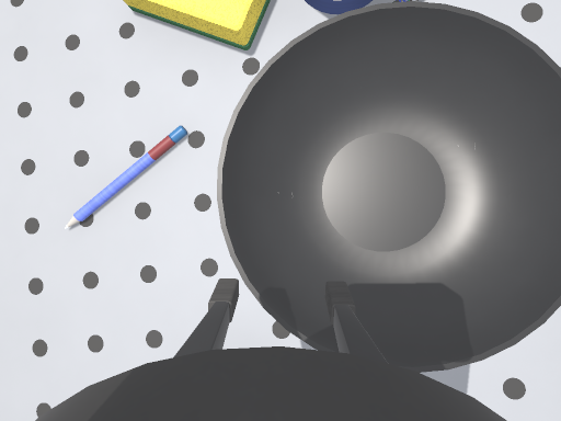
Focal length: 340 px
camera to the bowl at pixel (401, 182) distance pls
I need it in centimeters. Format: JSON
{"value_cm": 22.3}
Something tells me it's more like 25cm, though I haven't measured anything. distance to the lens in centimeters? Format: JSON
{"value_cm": 22.3}
